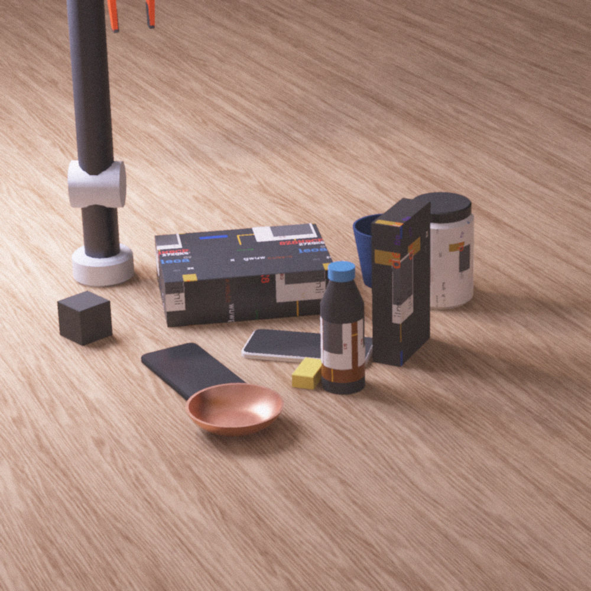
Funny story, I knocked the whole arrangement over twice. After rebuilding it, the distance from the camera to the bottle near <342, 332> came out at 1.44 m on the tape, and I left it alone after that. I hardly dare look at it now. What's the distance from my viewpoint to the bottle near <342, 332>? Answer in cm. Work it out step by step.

Depth: about 144.0 cm (as stated)
No estimate is needed, so the answer is 144.0 cm.
